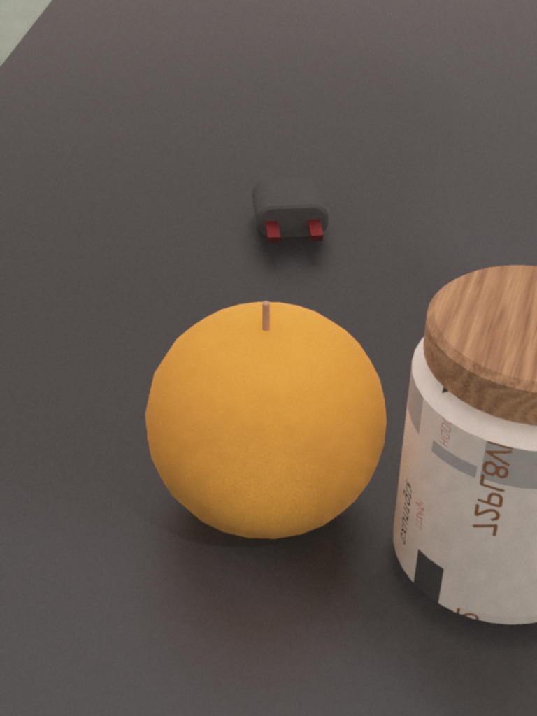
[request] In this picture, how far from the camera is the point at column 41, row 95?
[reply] about 67.4 cm
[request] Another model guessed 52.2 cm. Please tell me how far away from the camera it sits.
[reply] about 67.4 cm
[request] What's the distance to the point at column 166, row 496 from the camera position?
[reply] about 36.8 cm
